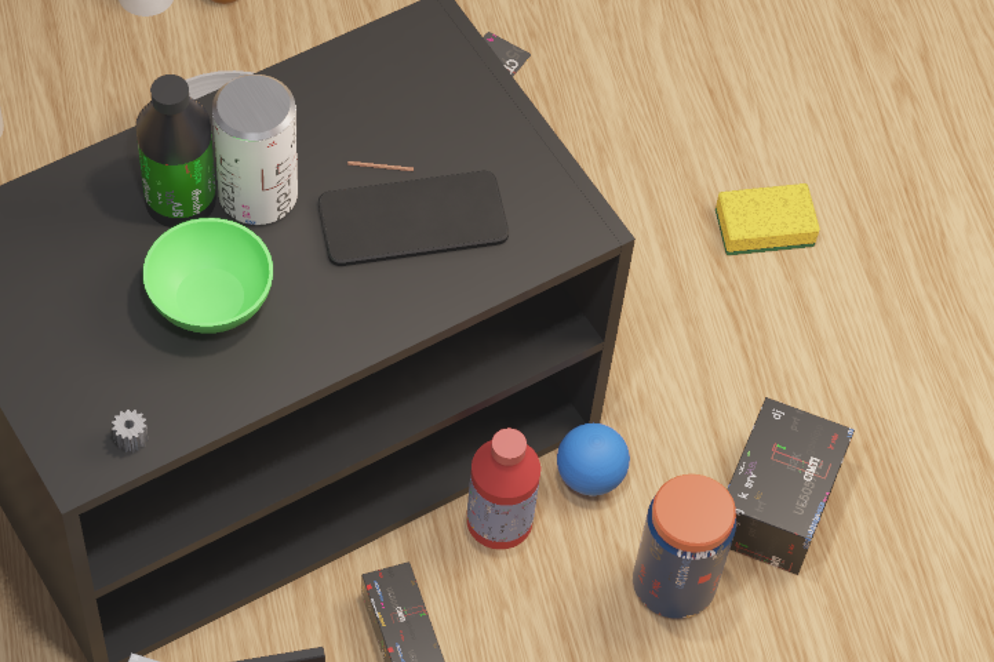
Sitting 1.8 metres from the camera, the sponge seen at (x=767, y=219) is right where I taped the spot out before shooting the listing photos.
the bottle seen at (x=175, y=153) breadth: 0.04 metres
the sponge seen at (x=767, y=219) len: 0.08 metres
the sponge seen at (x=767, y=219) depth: 1.8 metres
